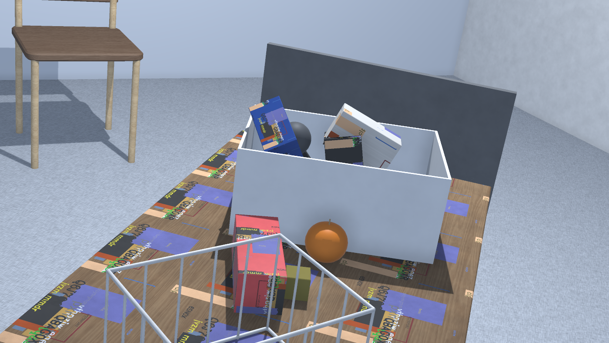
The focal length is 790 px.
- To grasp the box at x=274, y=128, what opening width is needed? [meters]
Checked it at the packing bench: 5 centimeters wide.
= 0.05
